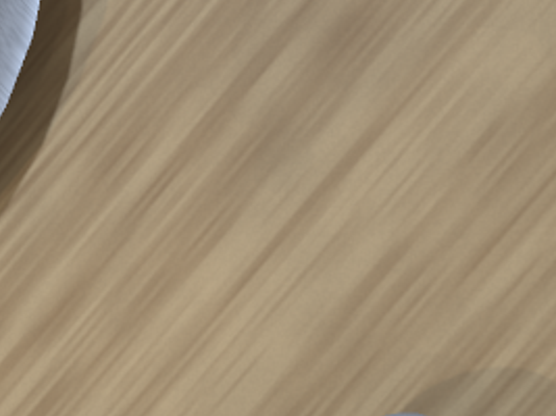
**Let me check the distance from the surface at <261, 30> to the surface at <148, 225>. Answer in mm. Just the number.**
49

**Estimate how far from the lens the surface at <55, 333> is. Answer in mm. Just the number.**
218

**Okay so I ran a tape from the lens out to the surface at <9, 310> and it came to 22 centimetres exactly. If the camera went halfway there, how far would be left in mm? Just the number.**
110

